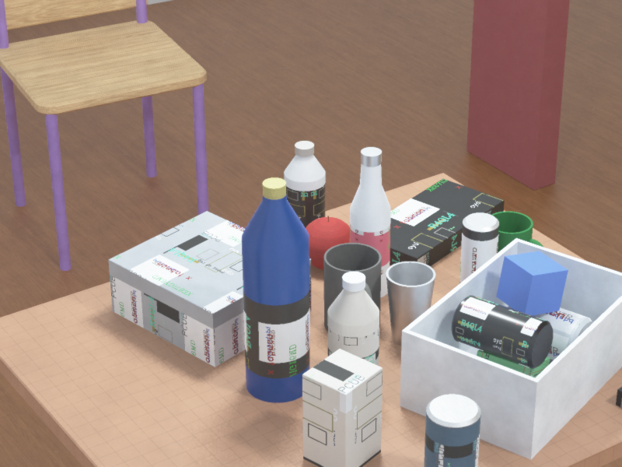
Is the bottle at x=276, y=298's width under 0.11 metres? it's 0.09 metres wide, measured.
Yes.

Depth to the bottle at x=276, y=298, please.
2.13 metres.

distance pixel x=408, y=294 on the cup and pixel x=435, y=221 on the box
0.35 metres.

